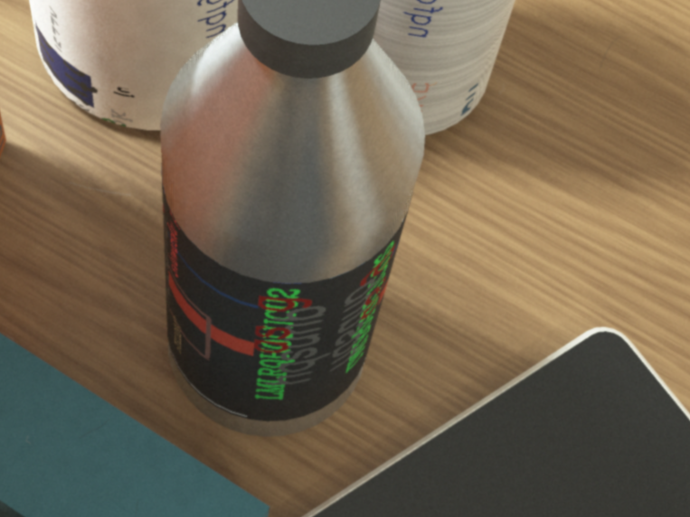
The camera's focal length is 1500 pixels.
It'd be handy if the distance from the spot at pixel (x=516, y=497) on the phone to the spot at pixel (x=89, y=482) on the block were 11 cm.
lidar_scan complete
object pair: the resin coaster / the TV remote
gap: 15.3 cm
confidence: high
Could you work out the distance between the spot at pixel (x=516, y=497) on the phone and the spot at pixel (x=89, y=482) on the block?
13.1 cm
